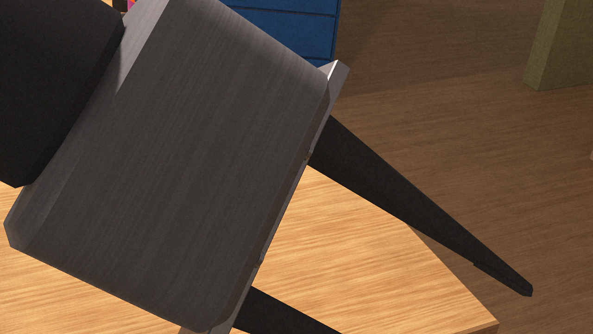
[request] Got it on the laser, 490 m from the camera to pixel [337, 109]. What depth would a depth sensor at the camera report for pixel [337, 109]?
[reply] Roughly 2.659 m. The 490 m figure must have the wrong number or unit.
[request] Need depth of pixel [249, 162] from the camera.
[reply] roughly 0.186 m
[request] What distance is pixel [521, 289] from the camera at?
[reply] roughly 0.259 m
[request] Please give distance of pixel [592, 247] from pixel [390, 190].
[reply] roughly 2.029 m
